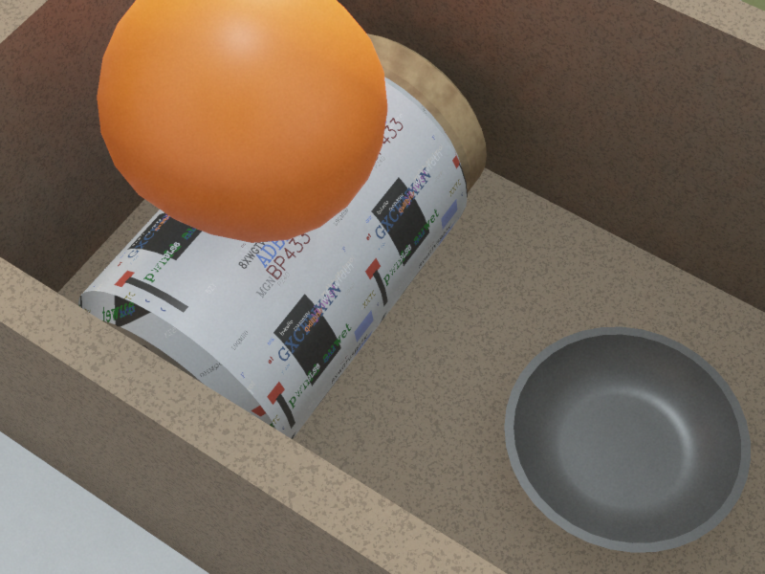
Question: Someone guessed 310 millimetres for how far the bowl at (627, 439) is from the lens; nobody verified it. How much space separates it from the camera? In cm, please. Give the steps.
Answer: Actual size: about 7.9 cm
Opposite edges: (516, 383), (739, 495)
Size in pixels = sqrt((739 - 516)^2 + (495 - 383)^2) = 250 px
Focal length: about 1200 px
Distance from the camera = focal length * actual size / size in pixels = 1200 * 7.9 / 250 = 37.9 cm
